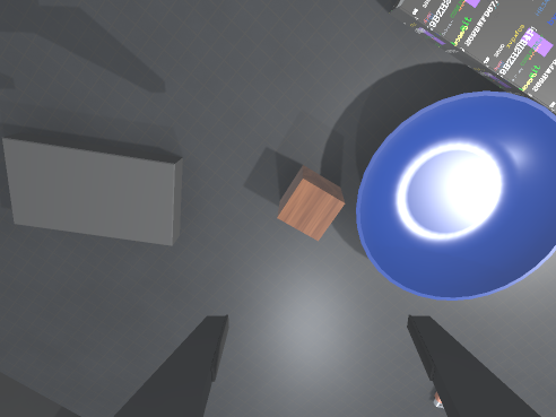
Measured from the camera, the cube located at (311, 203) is 27.1cm away.
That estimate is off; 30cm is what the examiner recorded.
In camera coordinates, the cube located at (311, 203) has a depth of 30cm.
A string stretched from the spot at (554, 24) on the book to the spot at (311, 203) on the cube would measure 21.7cm.
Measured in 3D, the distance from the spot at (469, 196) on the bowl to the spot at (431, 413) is 28.1cm.
